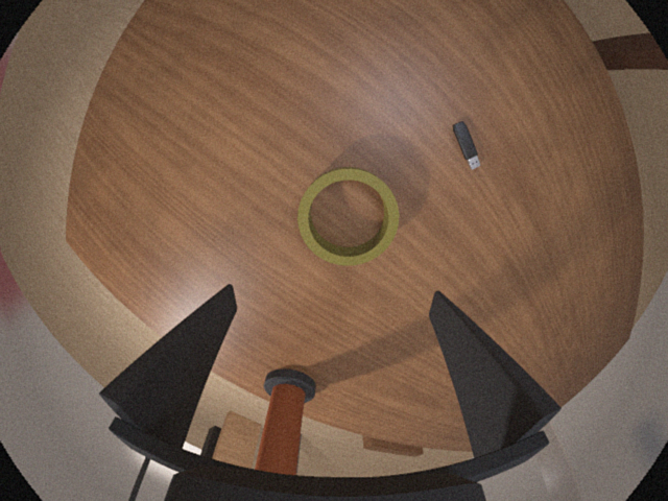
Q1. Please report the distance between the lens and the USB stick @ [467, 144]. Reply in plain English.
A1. The depth of the USB stick @ [467, 144] is 20 centimeters.

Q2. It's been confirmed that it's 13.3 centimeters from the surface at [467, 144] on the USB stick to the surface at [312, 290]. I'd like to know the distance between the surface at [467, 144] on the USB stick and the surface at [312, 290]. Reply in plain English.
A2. The Euclidean distance from the surface at [467, 144] on the USB stick to the surface at [312, 290] measures 13.3 centimeters.

